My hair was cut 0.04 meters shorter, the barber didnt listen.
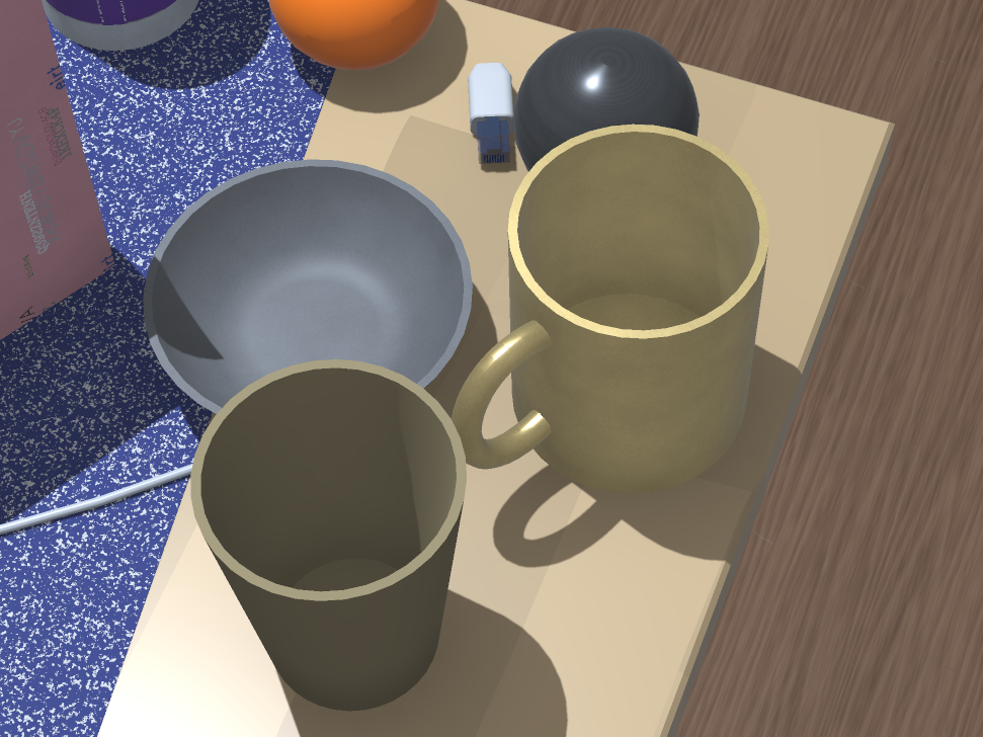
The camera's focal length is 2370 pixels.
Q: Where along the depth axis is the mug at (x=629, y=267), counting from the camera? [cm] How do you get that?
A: Physical span: about 8.0 cm
Endpoints: (509, 286), (755, 330)
Apparent span = sqrt((755 - 509)^2 + (330 - 286)^2) = 250 px
Distance = focal length * physical span / apparent span = 2370 * 8.0 / 250 = 75.8 cm
